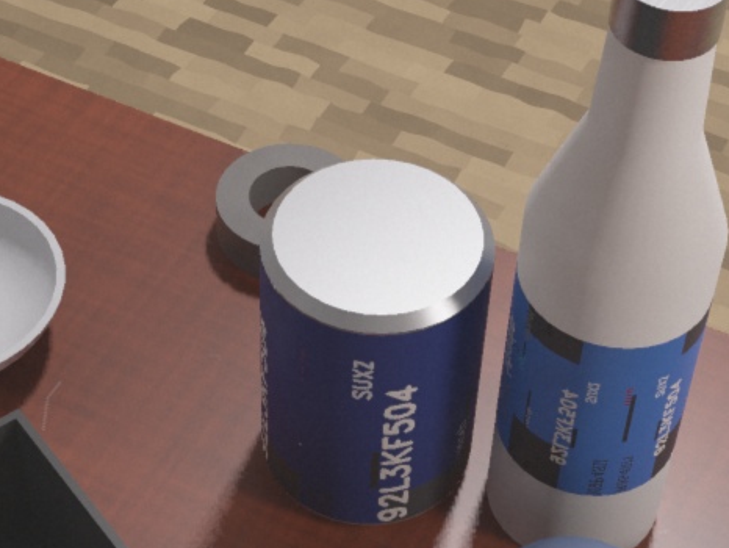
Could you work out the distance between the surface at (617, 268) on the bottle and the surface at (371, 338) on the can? 3.2 inches
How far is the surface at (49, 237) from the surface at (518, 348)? 8 inches
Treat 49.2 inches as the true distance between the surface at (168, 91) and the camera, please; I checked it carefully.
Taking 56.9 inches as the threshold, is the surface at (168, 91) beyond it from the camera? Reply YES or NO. NO
